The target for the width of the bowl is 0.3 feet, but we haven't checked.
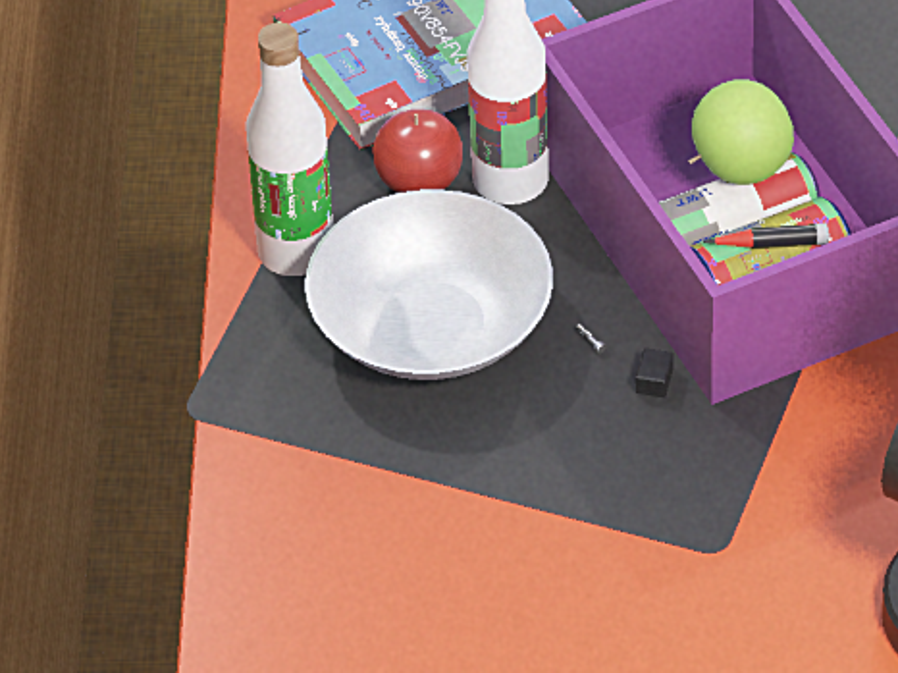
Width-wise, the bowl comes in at 0.6 feet.
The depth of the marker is 11.4 feet.
